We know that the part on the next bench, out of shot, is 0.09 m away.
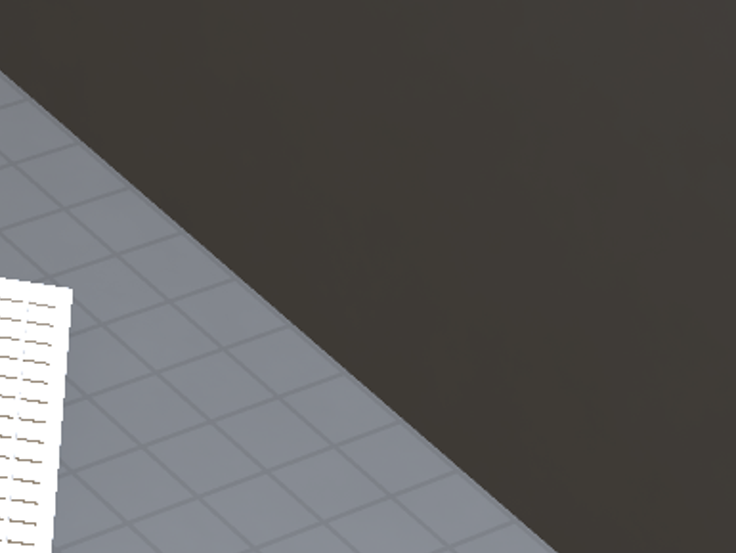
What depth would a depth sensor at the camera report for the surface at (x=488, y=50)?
Approx. 3.26 m
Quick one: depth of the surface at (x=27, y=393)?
Approx. 3.15 m
